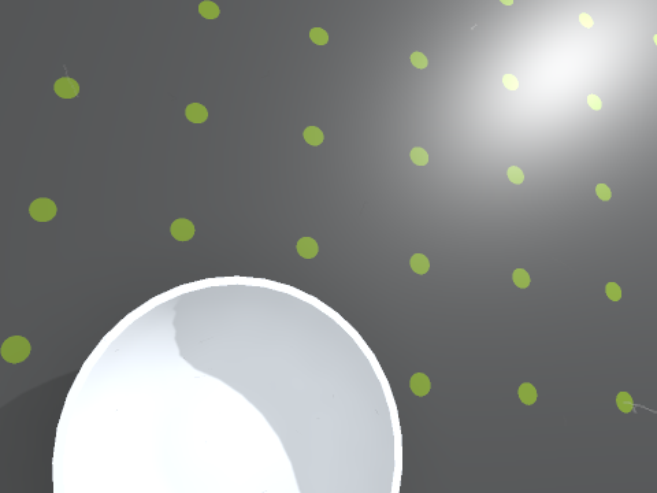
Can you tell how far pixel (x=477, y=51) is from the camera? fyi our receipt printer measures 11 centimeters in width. around 30.8 centimeters
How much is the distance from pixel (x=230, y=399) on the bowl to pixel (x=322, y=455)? around 4 centimeters
